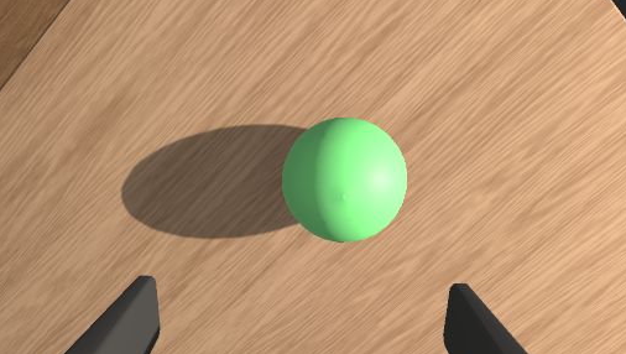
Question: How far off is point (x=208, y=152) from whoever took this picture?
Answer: Somewhere near 0.28 meters.

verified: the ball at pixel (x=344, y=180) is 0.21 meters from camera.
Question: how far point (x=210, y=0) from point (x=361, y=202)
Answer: I get 0.14 meters.

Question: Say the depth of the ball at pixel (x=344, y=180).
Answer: 0.21 meters, as you mentioned.

